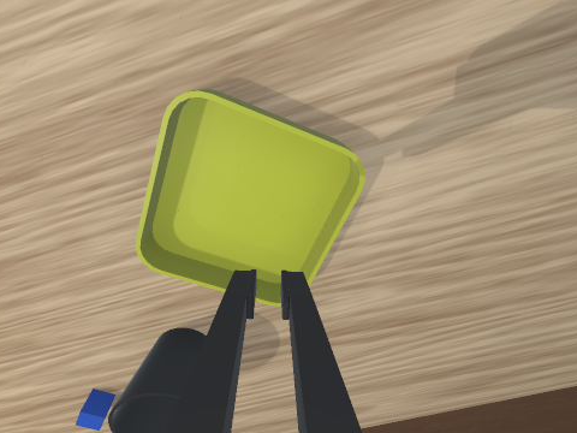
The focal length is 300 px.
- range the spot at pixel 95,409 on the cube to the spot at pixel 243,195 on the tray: 29.2 cm.
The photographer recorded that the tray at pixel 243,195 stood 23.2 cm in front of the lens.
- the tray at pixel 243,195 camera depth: 23.2 cm.
